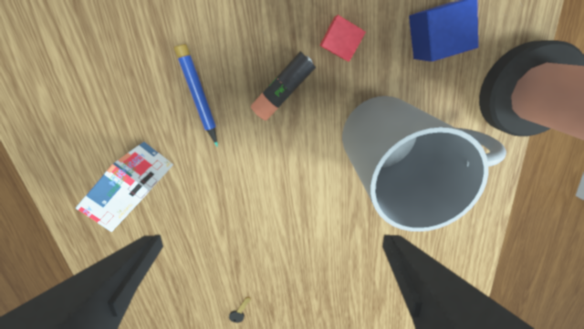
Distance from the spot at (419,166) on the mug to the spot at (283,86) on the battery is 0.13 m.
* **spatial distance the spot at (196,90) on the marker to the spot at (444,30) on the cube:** 0.187 m.
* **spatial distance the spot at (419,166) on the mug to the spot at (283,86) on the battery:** 0.13 m.
